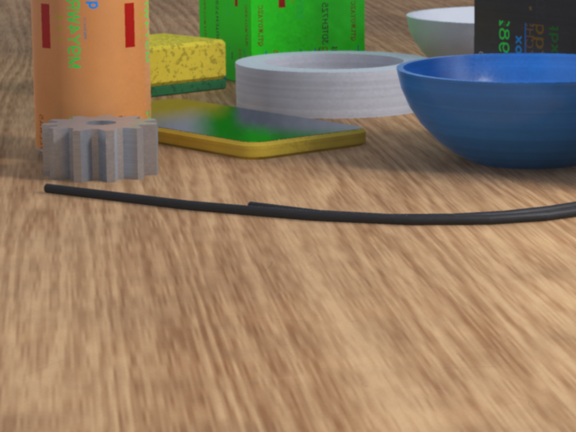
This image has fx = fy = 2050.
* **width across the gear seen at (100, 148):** 5 centimetres
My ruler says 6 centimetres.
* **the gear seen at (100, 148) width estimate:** 6 centimetres
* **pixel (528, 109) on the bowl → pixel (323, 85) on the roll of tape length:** 26 centimetres
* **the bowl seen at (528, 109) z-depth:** 104.5 centimetres
